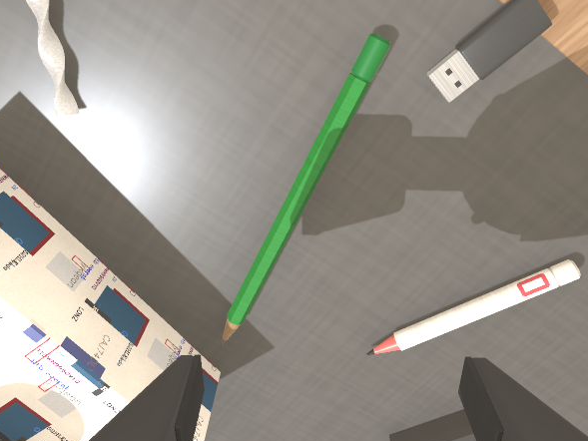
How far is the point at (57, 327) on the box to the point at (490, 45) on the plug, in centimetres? roughly 17.2 cm
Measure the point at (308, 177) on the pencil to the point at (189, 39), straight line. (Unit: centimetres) roughly 6.2 cm
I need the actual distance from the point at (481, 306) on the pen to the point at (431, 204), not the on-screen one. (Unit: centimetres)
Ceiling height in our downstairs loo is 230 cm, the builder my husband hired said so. roughly 4.9 cm
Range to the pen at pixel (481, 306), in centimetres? roughly 19.9 cm
